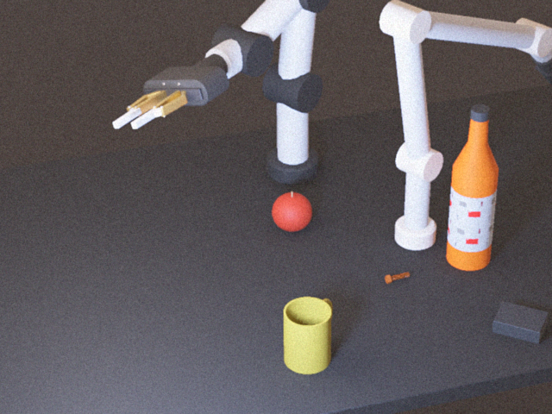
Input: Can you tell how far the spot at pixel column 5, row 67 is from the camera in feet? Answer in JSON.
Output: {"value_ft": 14.4}
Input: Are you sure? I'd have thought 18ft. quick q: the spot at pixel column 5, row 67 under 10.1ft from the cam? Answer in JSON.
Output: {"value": false}
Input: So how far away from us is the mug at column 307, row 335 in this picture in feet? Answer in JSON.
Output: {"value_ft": 6.9}
